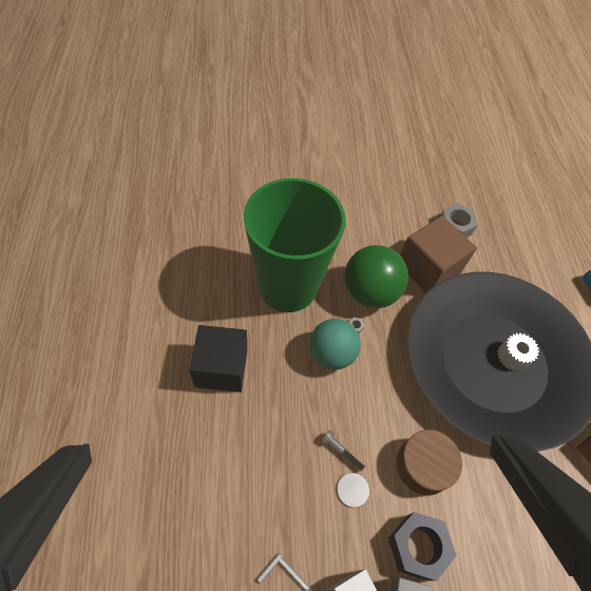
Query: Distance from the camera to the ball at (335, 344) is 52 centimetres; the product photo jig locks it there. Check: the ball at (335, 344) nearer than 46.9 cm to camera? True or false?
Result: false
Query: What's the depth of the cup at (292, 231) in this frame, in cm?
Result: 57.9 cm
